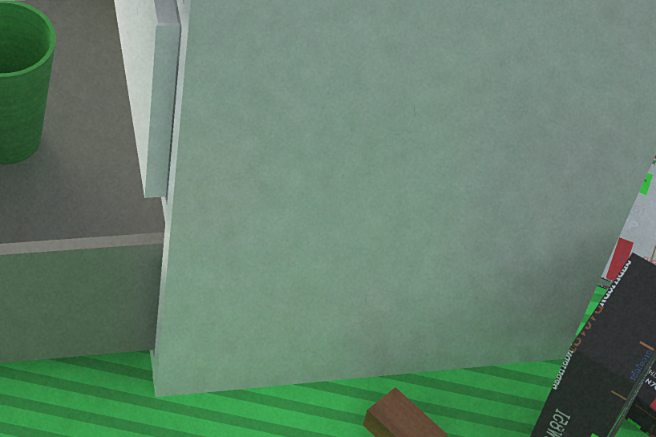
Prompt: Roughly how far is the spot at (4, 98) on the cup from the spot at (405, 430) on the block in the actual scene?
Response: 0.336 m

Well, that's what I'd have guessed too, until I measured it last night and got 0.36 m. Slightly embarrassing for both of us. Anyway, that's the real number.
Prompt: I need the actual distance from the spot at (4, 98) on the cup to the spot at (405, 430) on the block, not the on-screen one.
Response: 0.36 m

